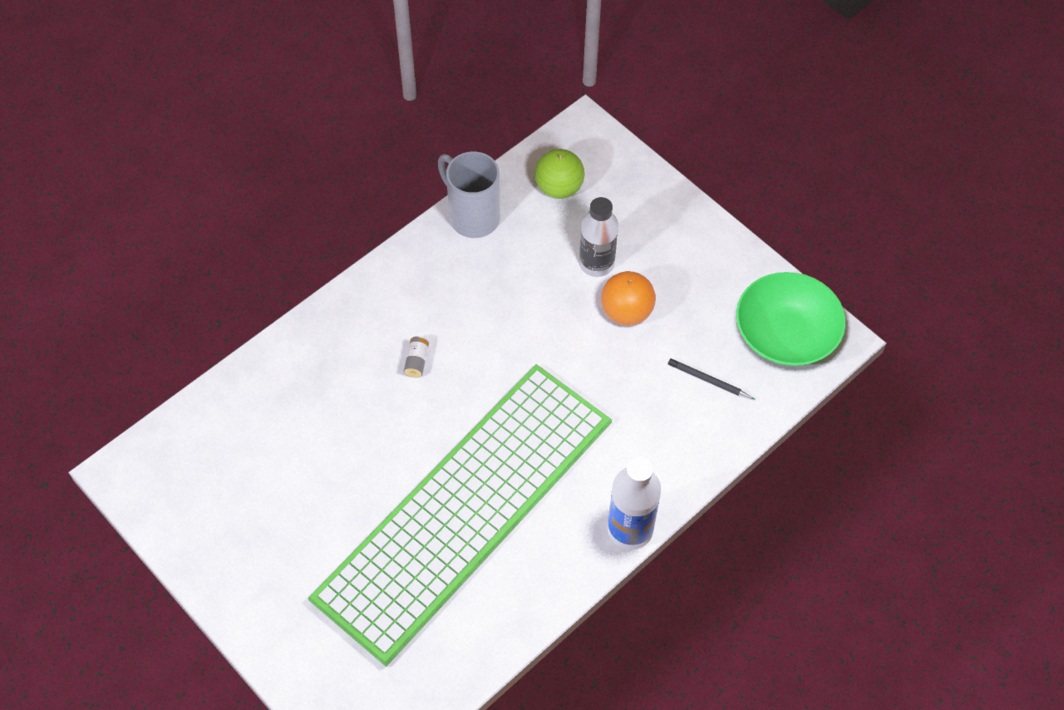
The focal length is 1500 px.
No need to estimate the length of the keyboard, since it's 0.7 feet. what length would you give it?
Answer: 0.7 feet
